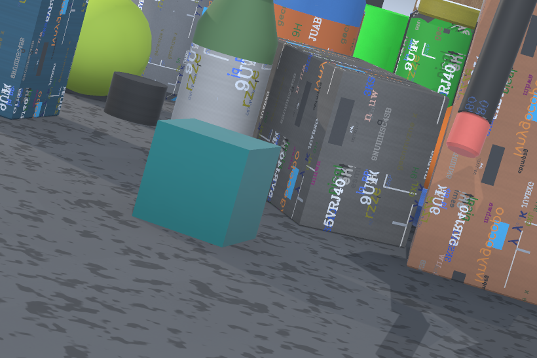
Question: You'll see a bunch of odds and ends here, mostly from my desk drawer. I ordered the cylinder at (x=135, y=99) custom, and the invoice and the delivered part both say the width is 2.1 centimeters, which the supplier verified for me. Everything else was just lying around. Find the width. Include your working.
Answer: Physical size ≈ 2.1 cm (from the question)
So the width is 2.1 cm.
